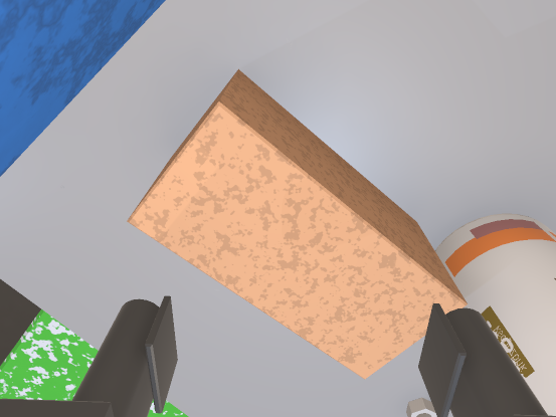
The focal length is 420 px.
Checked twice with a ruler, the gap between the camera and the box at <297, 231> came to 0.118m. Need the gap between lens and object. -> 0.118m
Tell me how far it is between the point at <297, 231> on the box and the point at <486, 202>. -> 0.1m
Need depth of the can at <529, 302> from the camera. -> 0.13m
